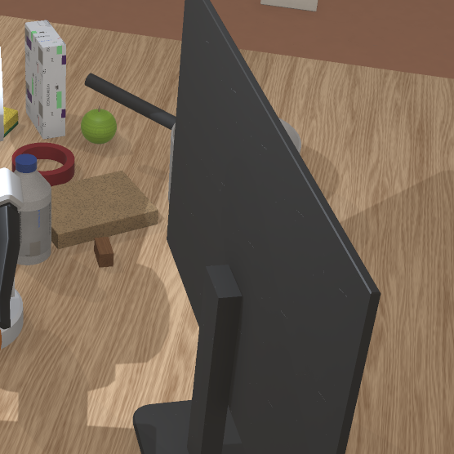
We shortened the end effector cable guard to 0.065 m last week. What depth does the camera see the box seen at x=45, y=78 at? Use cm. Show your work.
True size ≈ 19.3 cm
Opposite edges: (45, 20), (46, 138)
Apparent size = √((46 - 45)² + (138 - 20)²) = 118 px
Focal length ≈ 1150 px
Distance = focal length · true size / apparent size = 1150 · 19.3 / 118 = 188.1 cm
